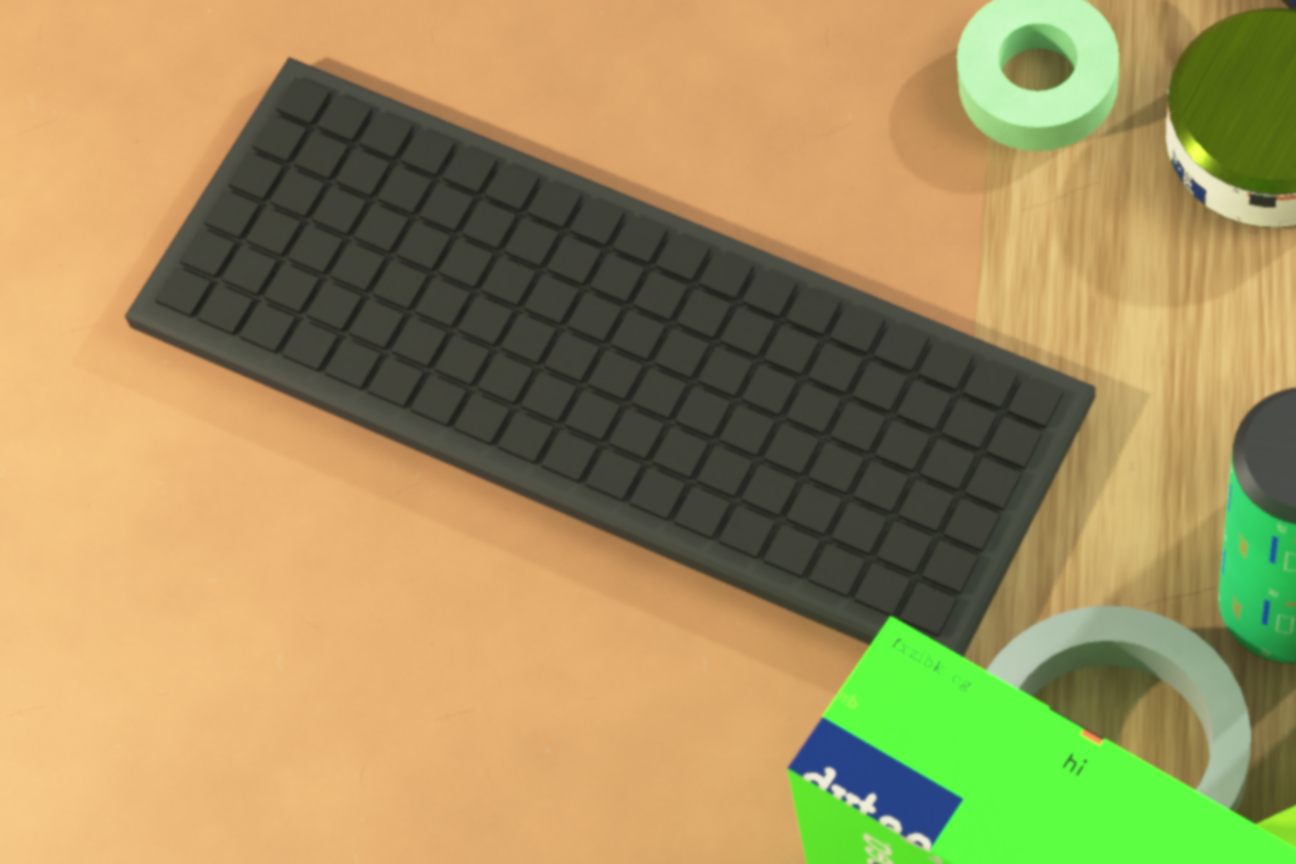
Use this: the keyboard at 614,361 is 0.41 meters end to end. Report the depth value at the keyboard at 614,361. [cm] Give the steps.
Real span = 41.0 cm (as stated)
Edge pixels: (202, 194), (1025, 533)
Span in pixels = √((1025 − 202)² + (533 − 194)²) = 890 px
Focal length ≈ 3630 px
Distance from the camera = focal length × real span ÷ span in pixels = 3630 × 41.0 ÷ 890 = 167.2 cm
